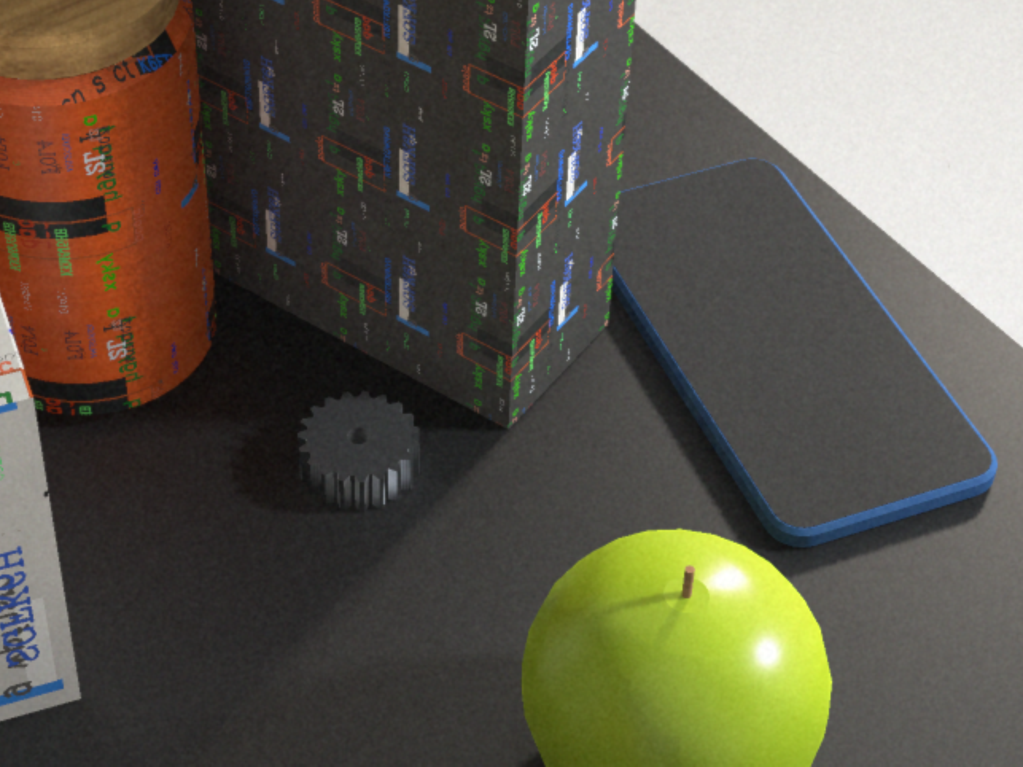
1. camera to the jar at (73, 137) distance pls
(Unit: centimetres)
approx. 65.6 centimetres
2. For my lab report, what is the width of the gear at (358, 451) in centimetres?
approx. 3.7 centimetres
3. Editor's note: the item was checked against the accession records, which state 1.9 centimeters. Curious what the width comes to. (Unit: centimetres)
1.9 centimetres
